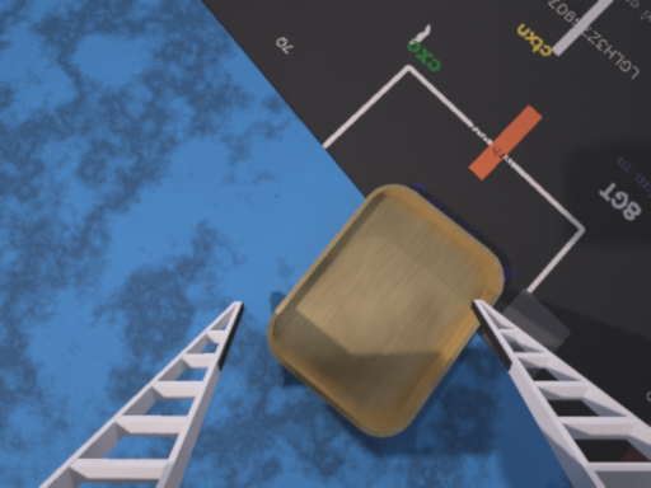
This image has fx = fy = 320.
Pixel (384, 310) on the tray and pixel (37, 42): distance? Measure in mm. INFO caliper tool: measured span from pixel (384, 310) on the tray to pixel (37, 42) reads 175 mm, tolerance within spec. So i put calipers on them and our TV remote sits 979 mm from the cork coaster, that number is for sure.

I get 175 mm.

